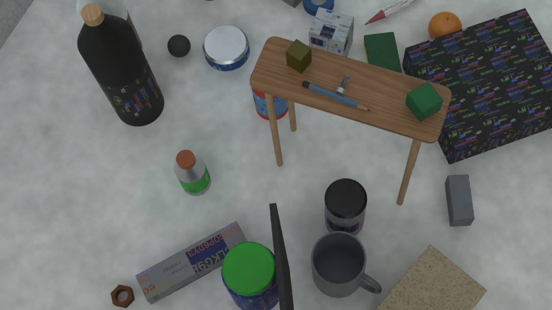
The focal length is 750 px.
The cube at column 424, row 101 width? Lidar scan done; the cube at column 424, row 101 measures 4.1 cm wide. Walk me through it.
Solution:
True span ≈ 4.1 cm (from the question)
Answer: 4.1 cm
